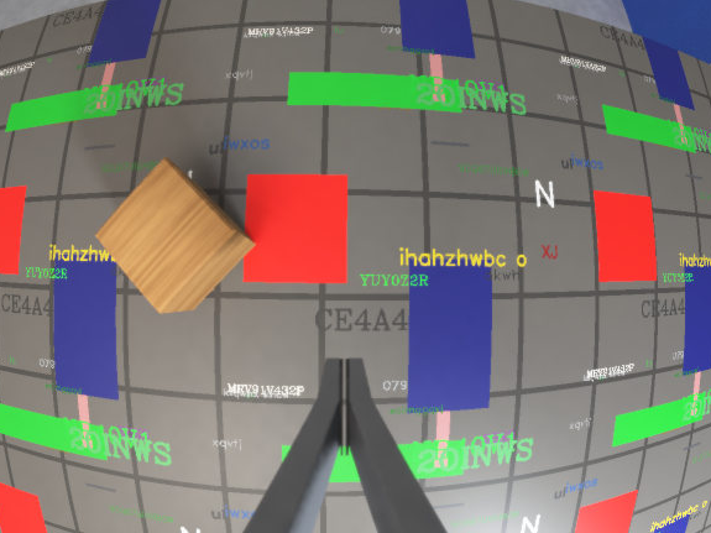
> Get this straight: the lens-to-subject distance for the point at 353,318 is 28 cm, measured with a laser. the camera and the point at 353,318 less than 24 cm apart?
no
